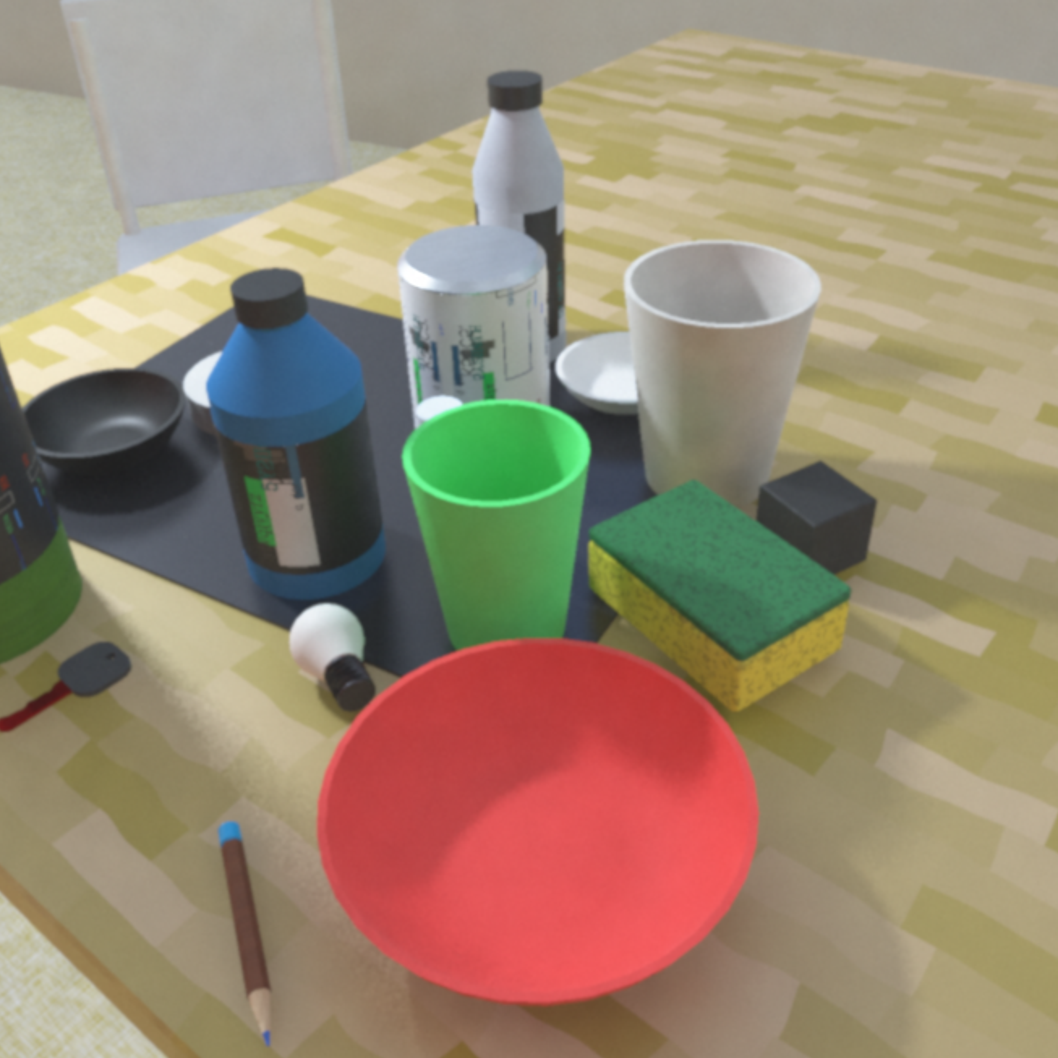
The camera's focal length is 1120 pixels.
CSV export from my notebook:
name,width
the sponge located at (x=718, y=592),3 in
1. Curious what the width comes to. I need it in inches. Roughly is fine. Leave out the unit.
3
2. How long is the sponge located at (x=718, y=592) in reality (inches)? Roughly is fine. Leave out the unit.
4
